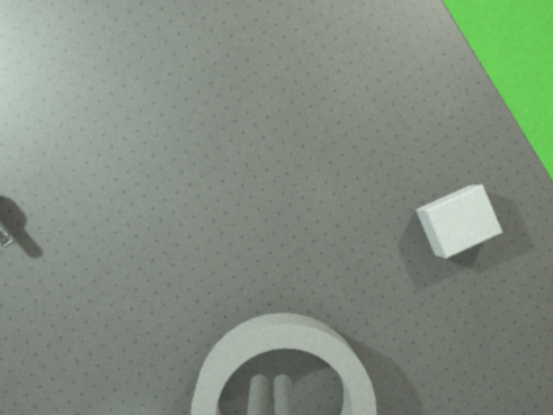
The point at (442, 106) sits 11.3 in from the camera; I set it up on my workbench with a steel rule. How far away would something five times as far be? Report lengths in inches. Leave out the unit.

56.5

